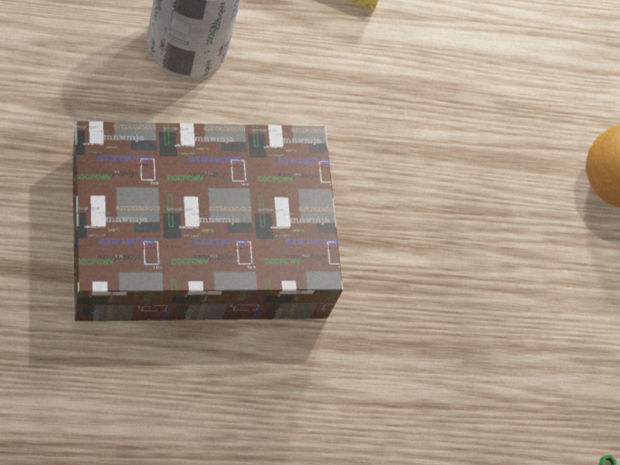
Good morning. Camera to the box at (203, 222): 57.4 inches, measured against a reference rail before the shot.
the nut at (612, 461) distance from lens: 59.7 inches
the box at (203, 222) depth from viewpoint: 57.4 inches
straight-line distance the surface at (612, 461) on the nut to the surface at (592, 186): 13.1 inches
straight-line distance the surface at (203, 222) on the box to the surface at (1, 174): 9.8 inches
